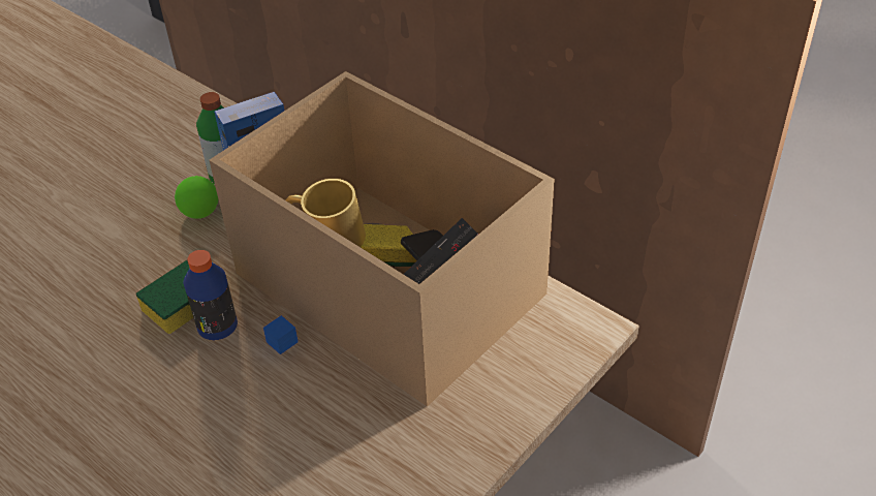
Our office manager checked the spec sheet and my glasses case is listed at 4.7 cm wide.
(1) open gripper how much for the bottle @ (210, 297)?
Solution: 5 cm
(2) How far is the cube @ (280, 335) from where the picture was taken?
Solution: 141 cm
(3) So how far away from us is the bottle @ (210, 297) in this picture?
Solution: 139 cm
